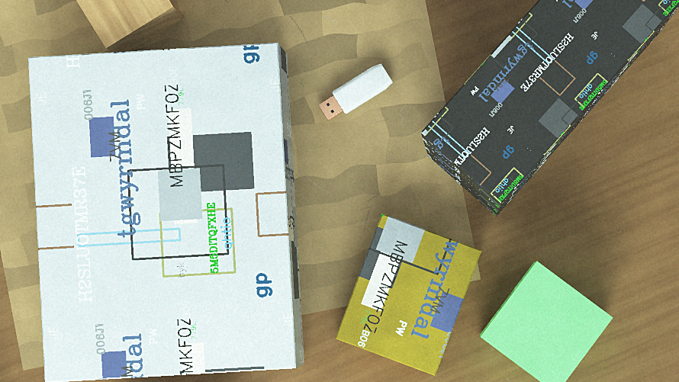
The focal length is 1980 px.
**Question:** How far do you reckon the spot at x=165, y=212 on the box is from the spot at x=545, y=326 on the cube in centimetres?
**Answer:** Estimated: 25 centimetres.

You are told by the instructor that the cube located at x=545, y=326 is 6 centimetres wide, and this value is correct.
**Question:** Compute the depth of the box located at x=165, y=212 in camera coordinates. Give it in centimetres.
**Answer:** 124 centimetres from the camera.

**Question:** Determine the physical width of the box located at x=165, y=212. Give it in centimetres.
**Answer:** 16 centimetres wide.

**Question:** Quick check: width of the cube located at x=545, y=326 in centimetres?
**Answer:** That's given as 6 centimetres.

